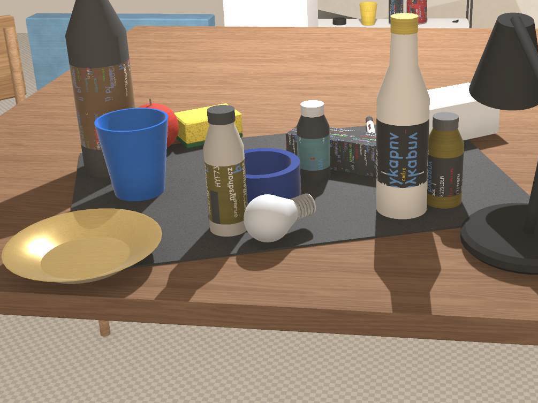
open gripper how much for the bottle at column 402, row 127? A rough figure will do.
Approximately 2 inches.
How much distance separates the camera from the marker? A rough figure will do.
Approximately 48 inches.
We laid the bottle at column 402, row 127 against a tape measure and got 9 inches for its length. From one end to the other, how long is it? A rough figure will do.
9 inches.
